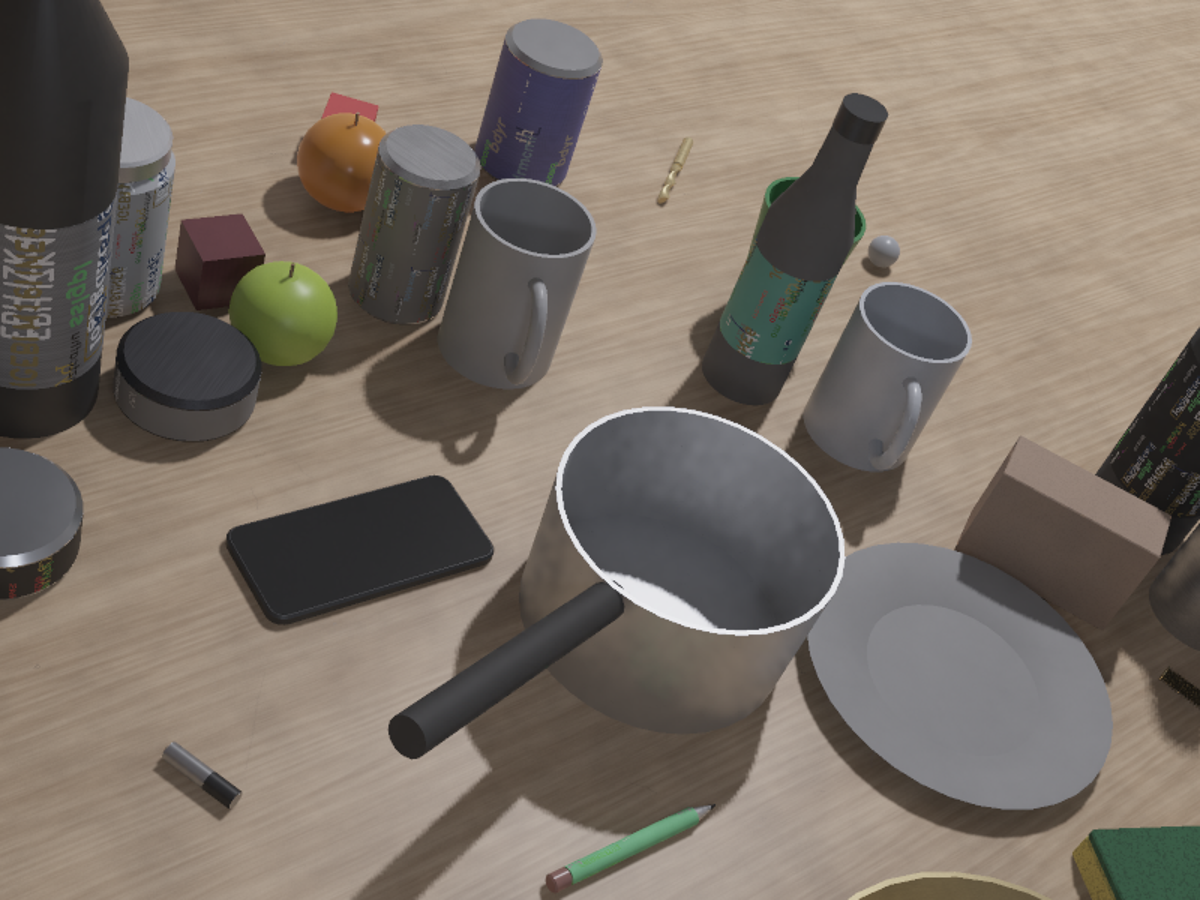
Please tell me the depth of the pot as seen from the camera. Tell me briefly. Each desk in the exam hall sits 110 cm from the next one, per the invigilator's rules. The depth of the pot is 101.6 cm.
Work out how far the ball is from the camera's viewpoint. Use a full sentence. The ball has a depth from the camera of 129.1 cm.
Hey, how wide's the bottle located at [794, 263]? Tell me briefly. For the bottle located at [794, 263], the width is 5.8 cm.
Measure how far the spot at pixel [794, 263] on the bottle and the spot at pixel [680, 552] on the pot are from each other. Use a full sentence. Measured in 3D, the distance from the spot at pixel [794, 263] on the bottle to the spot at pixel [680, 552] on the pot is 20.4 cm.
